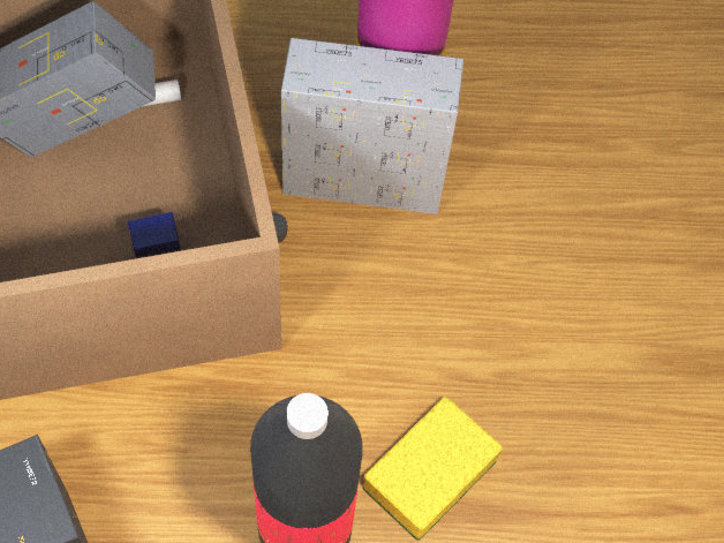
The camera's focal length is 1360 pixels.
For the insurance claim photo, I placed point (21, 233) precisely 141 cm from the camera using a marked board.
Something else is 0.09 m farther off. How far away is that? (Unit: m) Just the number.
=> 1.5
